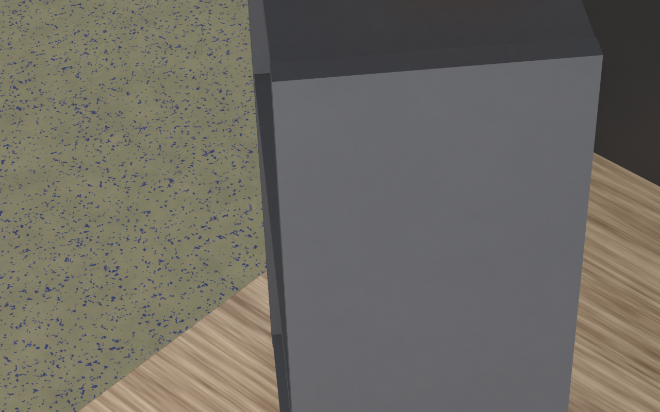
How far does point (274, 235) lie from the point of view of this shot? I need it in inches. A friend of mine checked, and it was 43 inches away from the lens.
43
